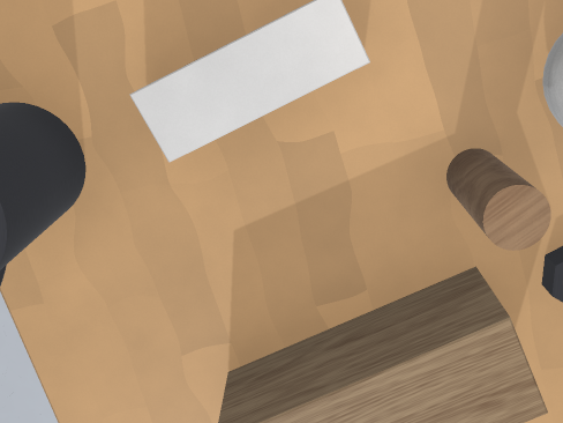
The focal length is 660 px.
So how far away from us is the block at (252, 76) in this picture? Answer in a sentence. It's 316 mm away.
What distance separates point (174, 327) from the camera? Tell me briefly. Close to 397 mm.
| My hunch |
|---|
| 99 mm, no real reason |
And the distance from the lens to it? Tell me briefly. Roughly 397 mm.
